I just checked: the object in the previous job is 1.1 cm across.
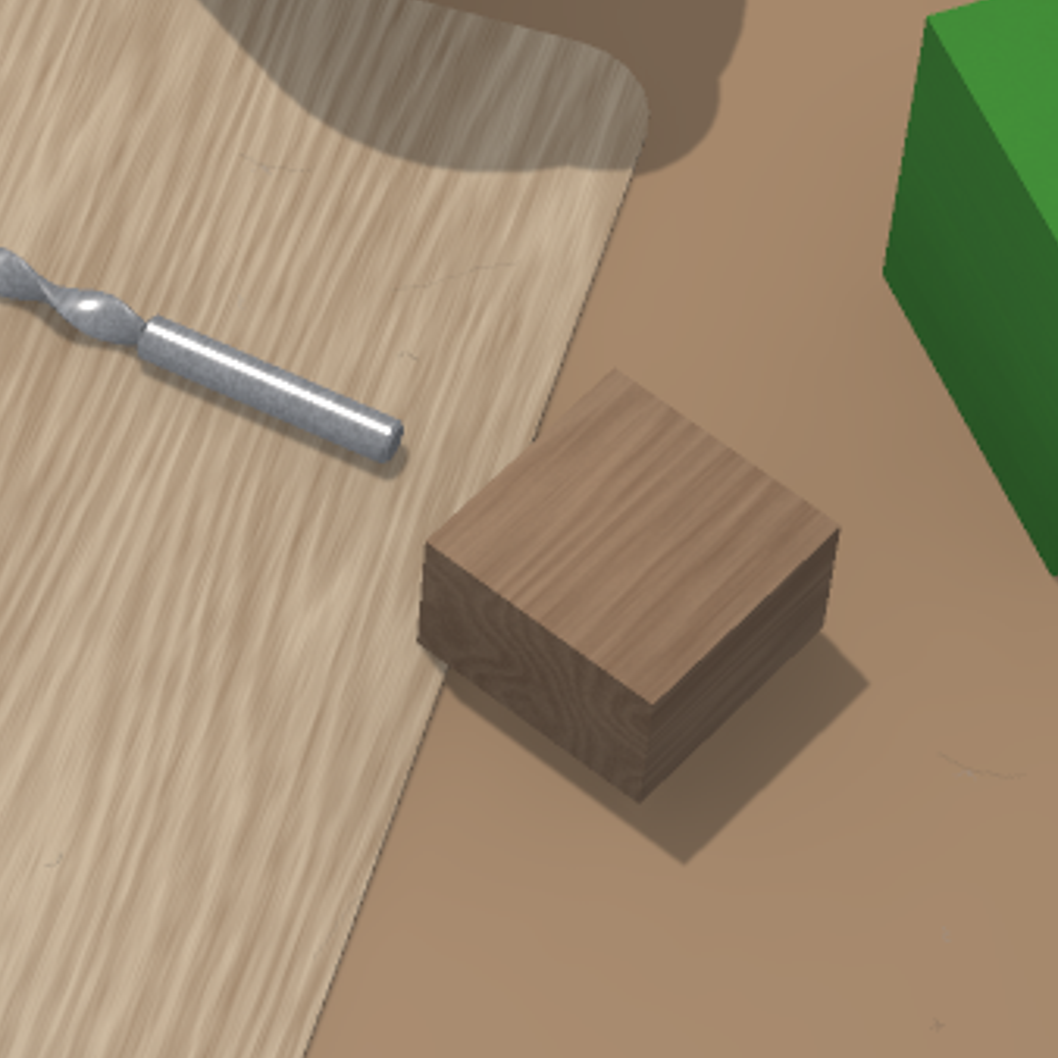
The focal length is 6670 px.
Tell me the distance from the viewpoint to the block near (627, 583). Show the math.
Actual size ≈ 4.5 cm
Edges: (488, 482), (761, 681)
Size in the image = √((761 − 488)² + (681 − 482)²) = 338 px
Distance from the camera = focal length × actual size / size in the image = 6670 × 4.5 / 338 = 88.8 cm
